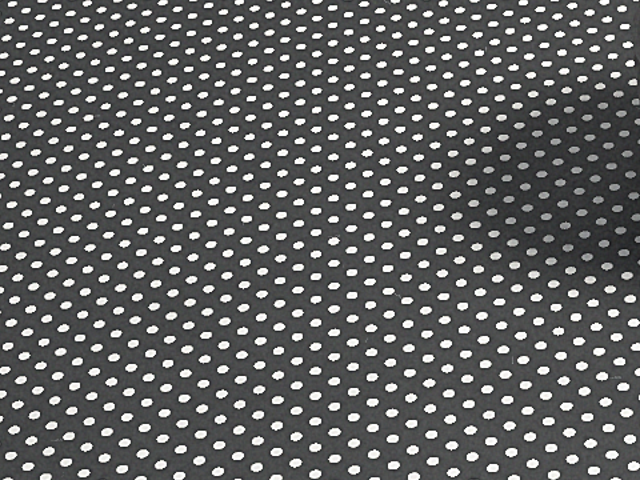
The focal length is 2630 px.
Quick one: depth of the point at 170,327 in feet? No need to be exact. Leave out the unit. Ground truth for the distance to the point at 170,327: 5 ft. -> 5
